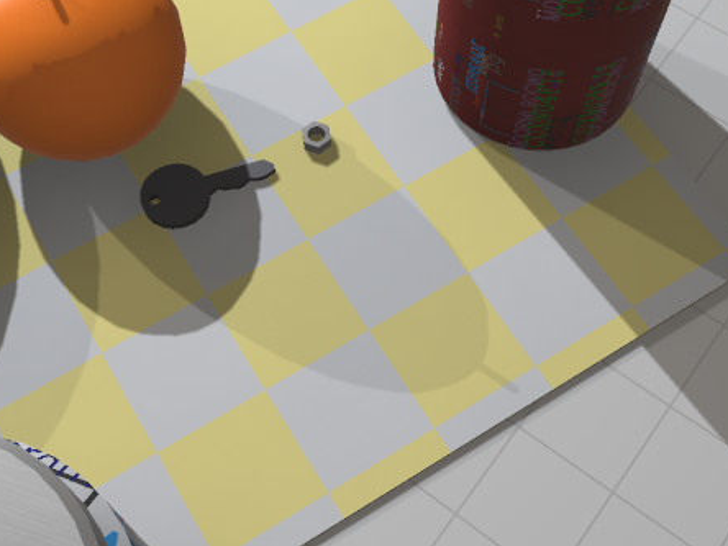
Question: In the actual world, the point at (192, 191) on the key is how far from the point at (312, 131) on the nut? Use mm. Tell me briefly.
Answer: 48 mm

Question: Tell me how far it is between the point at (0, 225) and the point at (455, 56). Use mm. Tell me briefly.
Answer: Roughly 166 mm.

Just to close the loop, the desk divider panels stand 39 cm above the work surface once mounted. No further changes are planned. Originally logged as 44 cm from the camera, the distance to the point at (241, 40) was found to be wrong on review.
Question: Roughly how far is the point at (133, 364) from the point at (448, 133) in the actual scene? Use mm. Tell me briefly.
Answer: Roughly 137 mm.

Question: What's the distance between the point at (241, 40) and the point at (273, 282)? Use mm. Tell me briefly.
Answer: About 101 mm.

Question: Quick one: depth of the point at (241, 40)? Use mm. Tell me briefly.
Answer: Estimated at 408 mm.

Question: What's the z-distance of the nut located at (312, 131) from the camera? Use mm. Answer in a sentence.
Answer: That's 389 mm.

